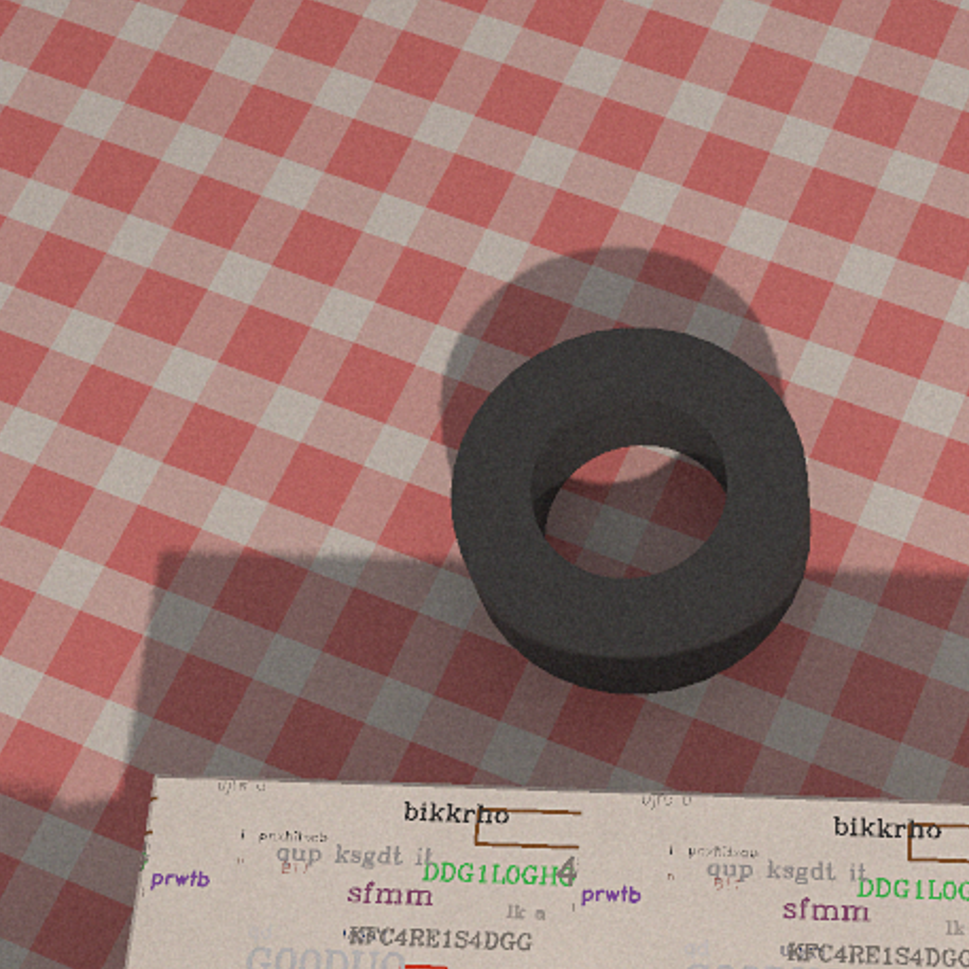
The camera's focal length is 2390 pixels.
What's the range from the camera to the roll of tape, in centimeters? 39.8
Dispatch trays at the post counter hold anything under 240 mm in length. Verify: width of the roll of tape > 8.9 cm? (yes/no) no
